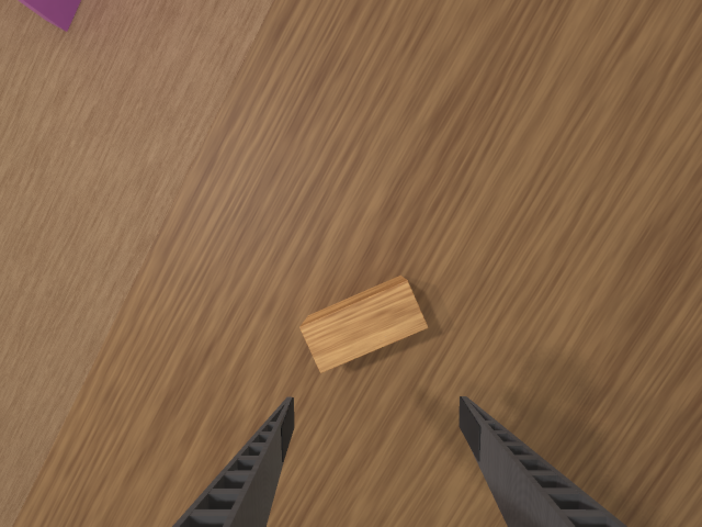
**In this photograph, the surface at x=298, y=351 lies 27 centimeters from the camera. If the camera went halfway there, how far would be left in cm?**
13.5 centimeters.

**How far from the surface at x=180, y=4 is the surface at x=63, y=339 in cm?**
125.8 centimeters.

